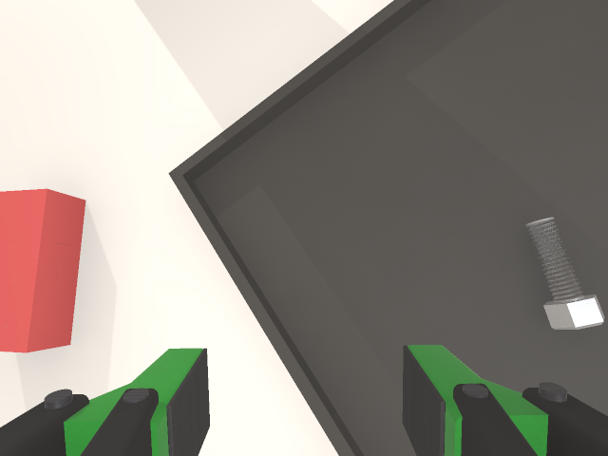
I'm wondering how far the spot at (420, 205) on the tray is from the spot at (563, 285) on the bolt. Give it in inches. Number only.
2.3
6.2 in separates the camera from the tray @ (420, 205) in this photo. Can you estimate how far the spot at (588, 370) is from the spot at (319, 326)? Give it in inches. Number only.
4
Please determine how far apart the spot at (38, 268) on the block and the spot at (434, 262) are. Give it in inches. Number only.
7.1
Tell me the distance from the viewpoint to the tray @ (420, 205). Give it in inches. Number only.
6.2
